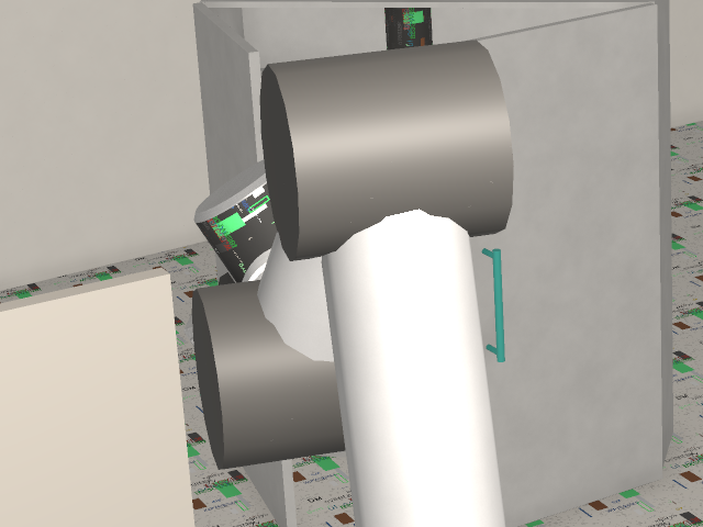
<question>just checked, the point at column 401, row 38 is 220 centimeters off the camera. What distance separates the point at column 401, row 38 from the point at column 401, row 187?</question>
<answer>Roughly 150.3 centimeters</answer>
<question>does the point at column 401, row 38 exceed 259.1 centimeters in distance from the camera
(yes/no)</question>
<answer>No</answer>
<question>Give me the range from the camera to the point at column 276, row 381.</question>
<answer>Roughly 76 centimeters</answer>
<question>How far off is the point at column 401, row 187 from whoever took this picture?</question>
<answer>Roughly 71.2 centimeters</answer>
